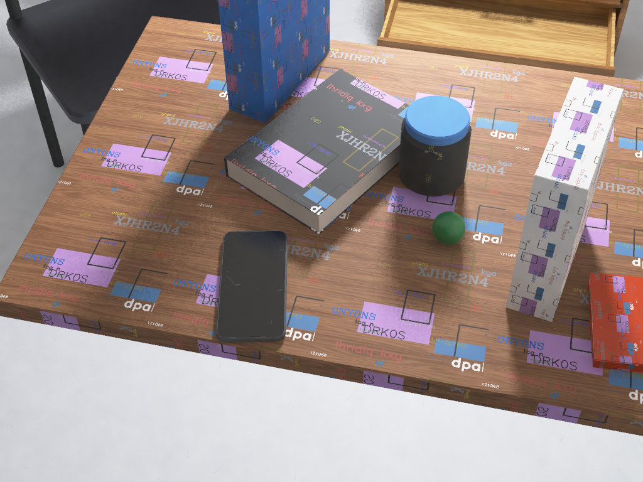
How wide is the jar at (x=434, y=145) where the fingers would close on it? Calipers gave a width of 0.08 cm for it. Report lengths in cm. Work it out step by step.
0.08 cm can't be right, so I'll go by the picture.
Distance ≈ 118.5 cm
Edge pixels: (400, 141), (469, 150)
Apparent size = √((469 − 400)² + (150 − 141)²) = 70 px
Focal length ≈ 980 px
Physical size = distance × apparent size ÷ focal length = 118.5 × 70 ÷ 980 = 8.5 cm
